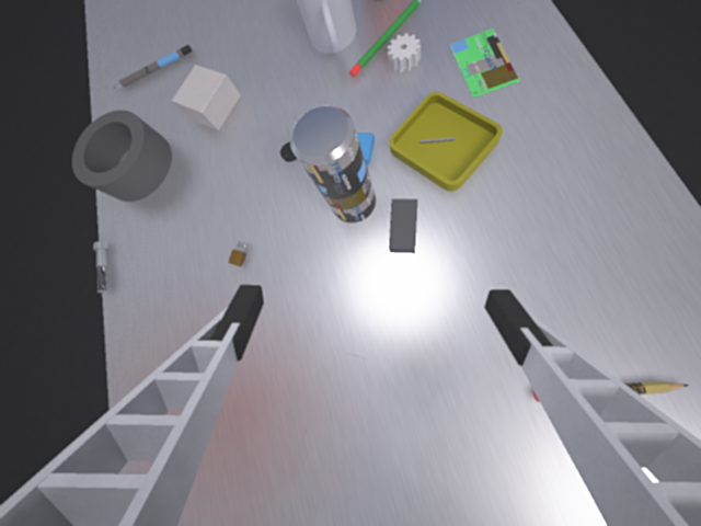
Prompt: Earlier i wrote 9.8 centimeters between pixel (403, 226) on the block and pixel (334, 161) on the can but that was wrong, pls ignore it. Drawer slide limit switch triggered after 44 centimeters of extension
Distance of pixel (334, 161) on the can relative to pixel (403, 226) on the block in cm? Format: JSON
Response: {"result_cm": 11.9}

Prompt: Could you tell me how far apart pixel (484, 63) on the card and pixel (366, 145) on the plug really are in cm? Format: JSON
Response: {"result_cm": 17.6}

